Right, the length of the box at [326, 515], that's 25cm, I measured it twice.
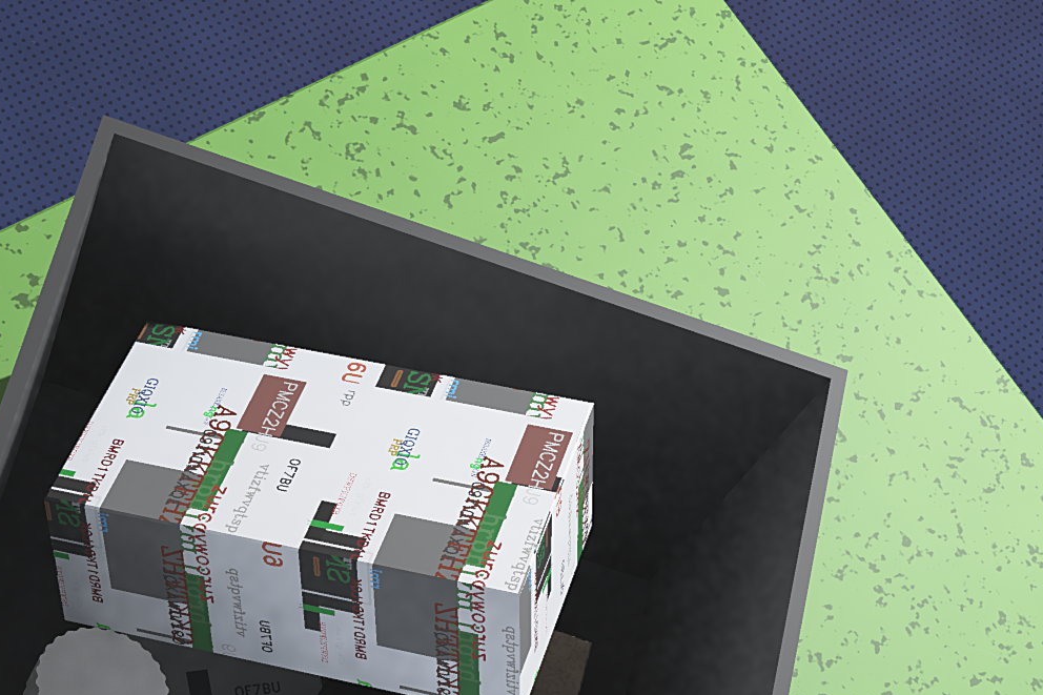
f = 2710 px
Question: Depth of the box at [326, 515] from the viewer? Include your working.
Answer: True size ≈ 25.0 cm (as stated)
Opposite edges: (70, 455), (575, 565)
Apparent size = √((575 - 70)² + (565 - 455)²) = 517 px
Distance = focal length × true size / apparent size = 2710 × 25.0 / 517 = 131.0 cm
